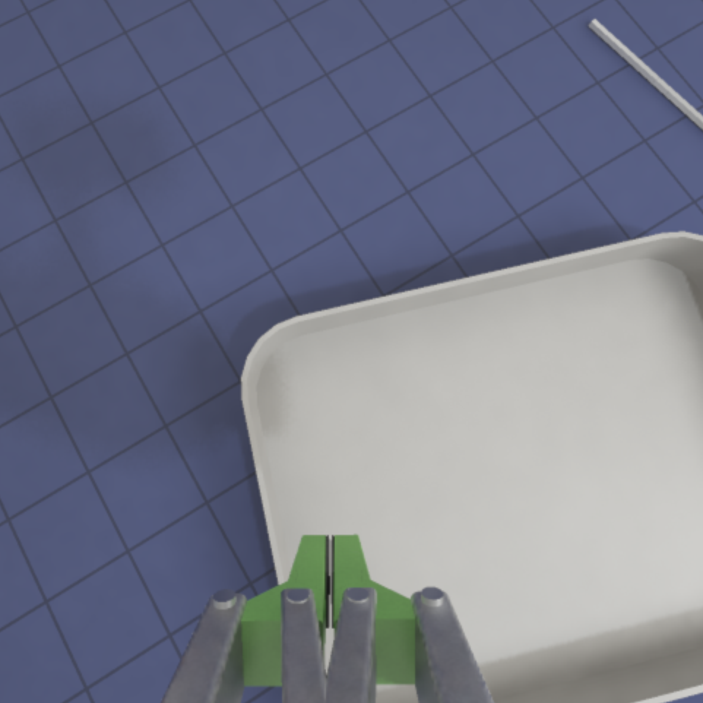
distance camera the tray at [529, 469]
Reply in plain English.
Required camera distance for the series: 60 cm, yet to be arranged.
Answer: The camera is 23.6 cm from the tray at [529, 469].
